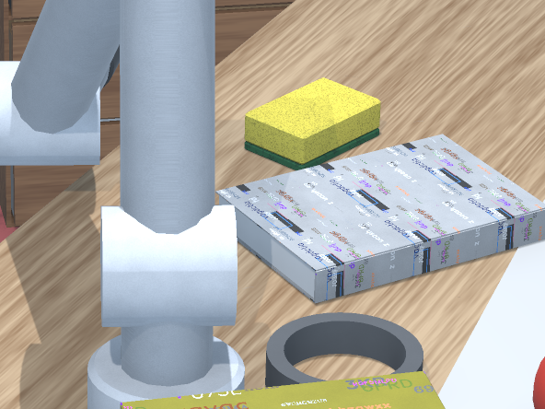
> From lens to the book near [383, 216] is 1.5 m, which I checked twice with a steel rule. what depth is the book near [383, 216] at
1.5 m
